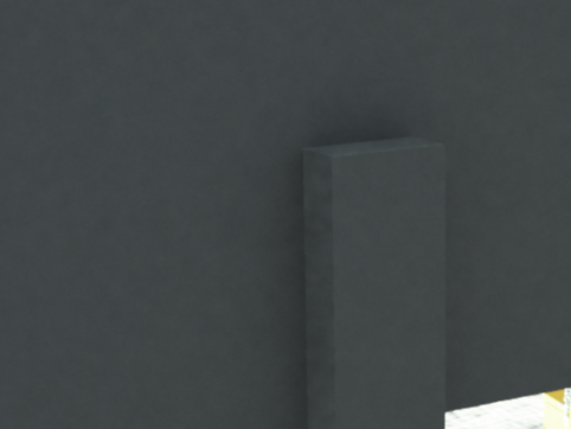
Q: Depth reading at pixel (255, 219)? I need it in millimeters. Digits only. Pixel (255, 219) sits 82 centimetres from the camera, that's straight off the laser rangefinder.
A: 820
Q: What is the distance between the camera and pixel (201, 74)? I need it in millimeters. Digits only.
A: 794
